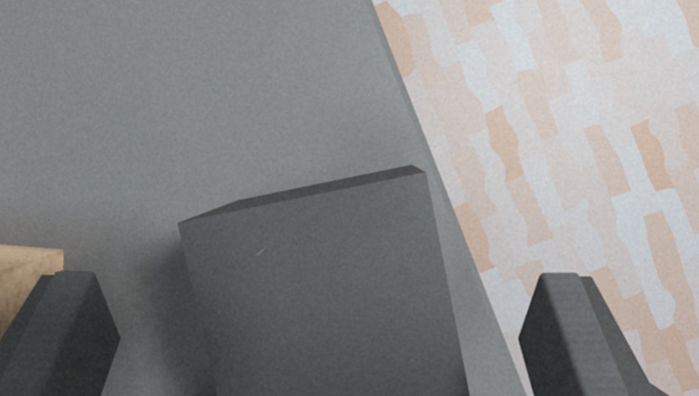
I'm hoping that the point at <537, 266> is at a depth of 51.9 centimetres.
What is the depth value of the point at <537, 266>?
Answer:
The distance from the camera to the point at <537, 266> is 99.8 centimetres.
